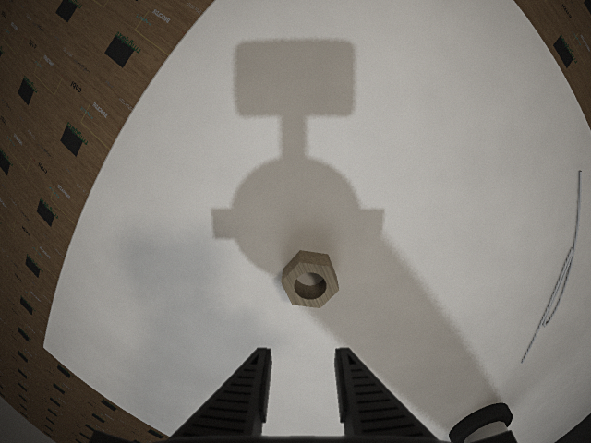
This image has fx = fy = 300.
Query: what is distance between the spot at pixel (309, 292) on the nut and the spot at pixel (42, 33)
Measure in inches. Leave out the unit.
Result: 55.5
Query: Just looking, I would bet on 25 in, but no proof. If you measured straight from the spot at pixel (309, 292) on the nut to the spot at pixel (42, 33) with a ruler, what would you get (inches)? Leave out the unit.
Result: 55.5
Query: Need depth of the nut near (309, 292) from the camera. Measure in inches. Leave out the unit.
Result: 7.6
